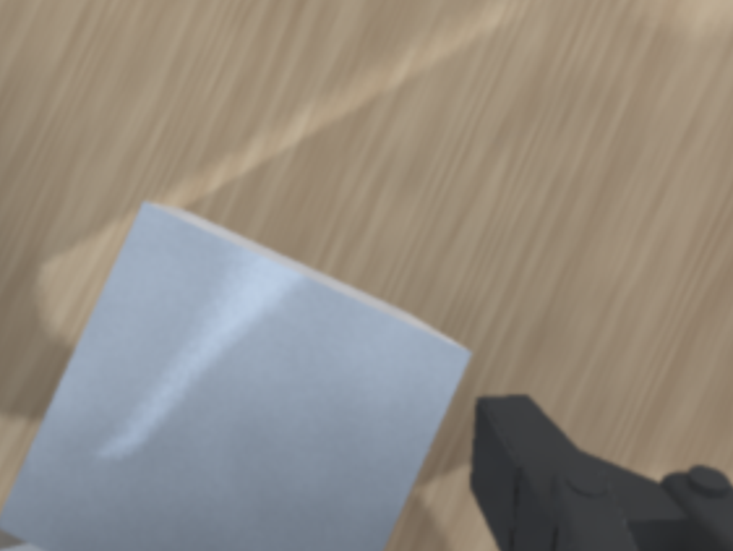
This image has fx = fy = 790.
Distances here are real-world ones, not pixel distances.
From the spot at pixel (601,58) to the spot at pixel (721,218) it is 3.3 cm.
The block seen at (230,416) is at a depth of 9.5 cm.
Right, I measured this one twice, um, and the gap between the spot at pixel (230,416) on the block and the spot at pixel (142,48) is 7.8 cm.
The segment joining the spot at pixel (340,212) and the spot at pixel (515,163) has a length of 3.4 cm.
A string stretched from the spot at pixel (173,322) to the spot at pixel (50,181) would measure 5.9 cm.
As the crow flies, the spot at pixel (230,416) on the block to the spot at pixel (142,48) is 7.8 cm.
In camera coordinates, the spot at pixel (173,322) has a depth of 10.3 cm.
